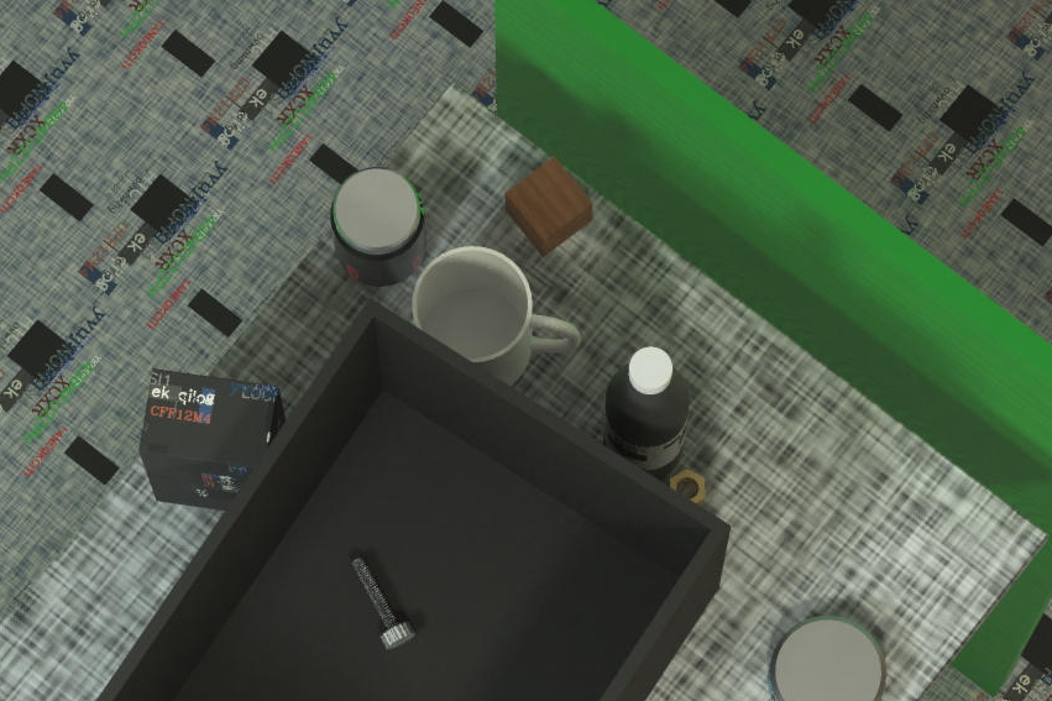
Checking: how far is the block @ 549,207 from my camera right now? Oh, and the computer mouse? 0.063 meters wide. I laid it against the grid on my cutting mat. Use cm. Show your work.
True span: about 5.4 cm
Edge pixels: (519, 228), (576, 185)
Span in pixels = sqrt((576 - 519)^2 + (228 - 185)^2) = 71 px
Focal length: about 4780 px
Depth = focal length * true span / span in pixels = 4780 * 5.4 / 71 = 363.5 cm
